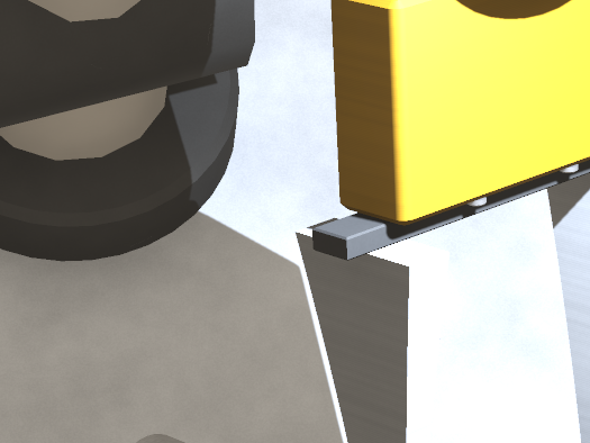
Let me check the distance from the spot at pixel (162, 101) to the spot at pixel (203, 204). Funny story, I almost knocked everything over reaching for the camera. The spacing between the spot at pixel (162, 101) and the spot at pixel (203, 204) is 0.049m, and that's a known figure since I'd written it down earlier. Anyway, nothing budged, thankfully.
0.049m.

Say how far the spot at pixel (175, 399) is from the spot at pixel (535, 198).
0.184m.

